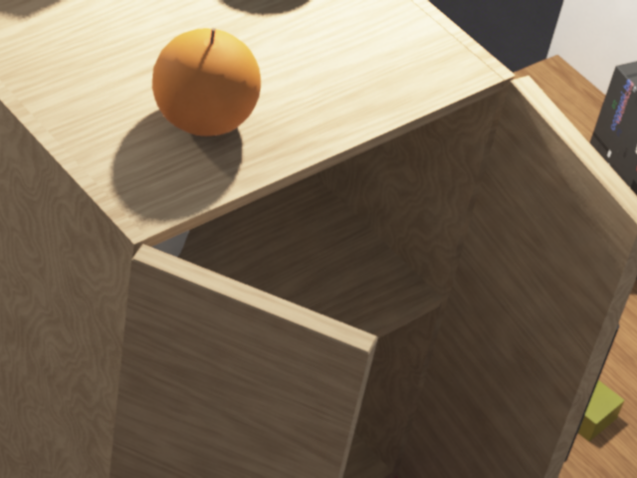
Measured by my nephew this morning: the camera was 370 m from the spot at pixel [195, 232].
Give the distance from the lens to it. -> That 370 m doesn't fit this picture. I'd estimate 1.262 m.
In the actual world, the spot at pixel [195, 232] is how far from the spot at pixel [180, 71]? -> Approx. 0.281 m
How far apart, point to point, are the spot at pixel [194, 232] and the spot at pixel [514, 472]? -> Approx. 0.279 m
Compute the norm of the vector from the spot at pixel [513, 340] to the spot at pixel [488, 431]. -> Approx. 0.092 m
